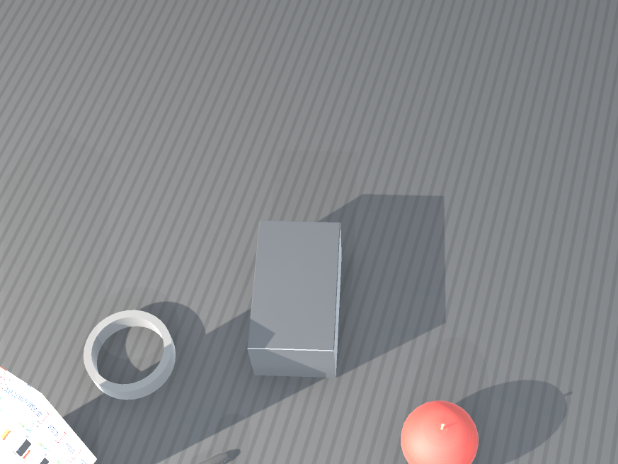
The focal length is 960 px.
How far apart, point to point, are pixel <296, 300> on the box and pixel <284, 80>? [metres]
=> 0.351 meters
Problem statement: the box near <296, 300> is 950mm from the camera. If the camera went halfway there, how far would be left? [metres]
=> 0.475 meters
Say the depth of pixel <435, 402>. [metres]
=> 0.906 meters
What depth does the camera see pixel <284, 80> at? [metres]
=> 1.177 meters
